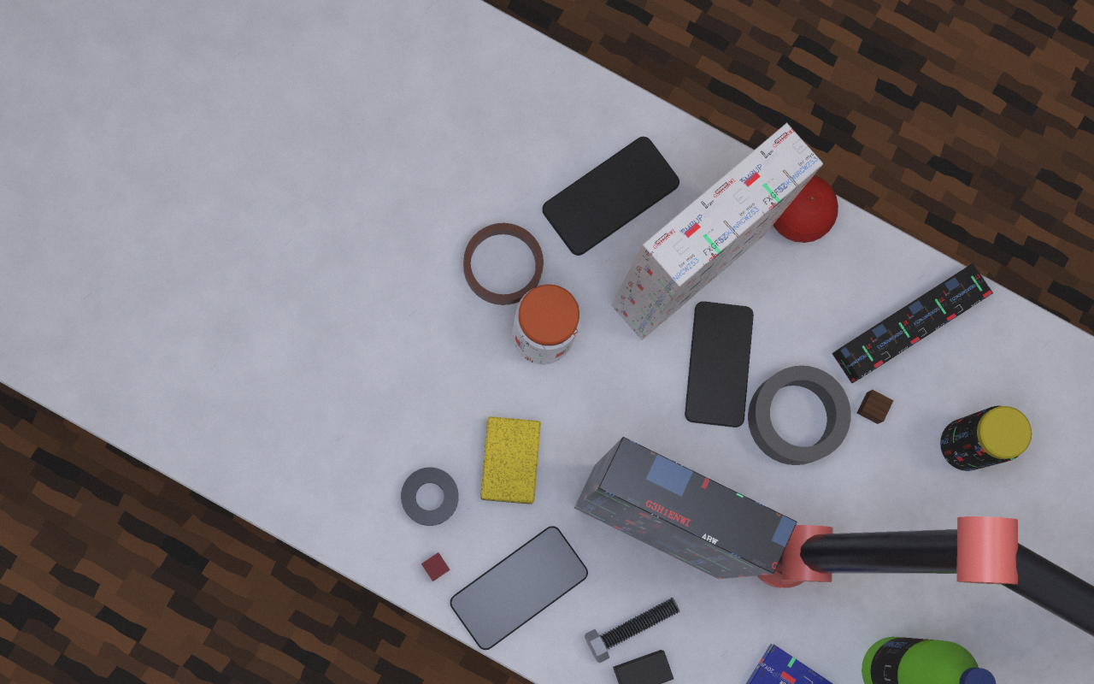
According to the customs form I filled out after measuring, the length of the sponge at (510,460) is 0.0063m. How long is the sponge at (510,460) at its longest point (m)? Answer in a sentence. That 0.0063m doesn't fit this picture. I'd estimate 0.09m.
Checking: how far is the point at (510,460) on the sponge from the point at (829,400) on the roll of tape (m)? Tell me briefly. Roughly 0.37m.
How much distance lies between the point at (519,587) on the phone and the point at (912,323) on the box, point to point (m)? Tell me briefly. About 0.54m, straight-line.
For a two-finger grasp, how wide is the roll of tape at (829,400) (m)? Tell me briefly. Looks like 0.12m.
